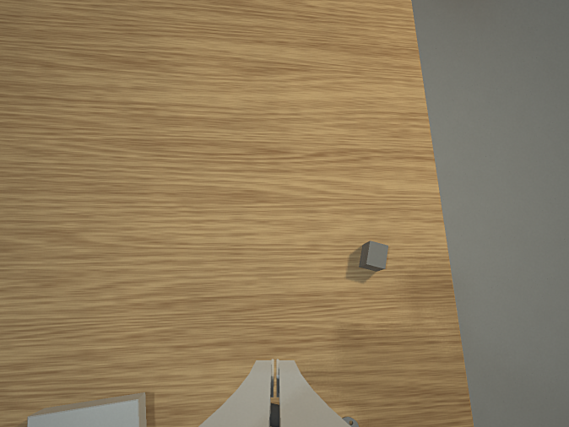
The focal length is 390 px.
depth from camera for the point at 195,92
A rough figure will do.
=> Somewhere near 17 in.
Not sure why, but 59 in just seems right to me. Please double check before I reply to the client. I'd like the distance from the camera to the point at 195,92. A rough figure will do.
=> About 17 in from the camera.
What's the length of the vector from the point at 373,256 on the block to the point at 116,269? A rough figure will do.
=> About 10 in, straight-line.
